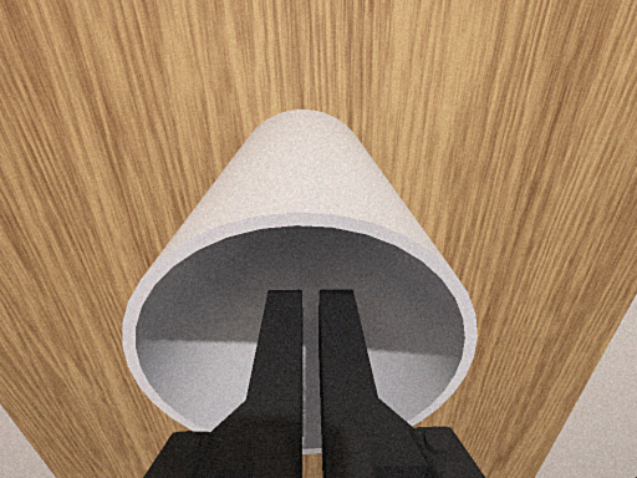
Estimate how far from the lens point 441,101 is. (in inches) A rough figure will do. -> 7in
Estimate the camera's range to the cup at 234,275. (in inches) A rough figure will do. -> 6in
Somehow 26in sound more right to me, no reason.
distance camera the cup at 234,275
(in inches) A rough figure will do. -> 6in
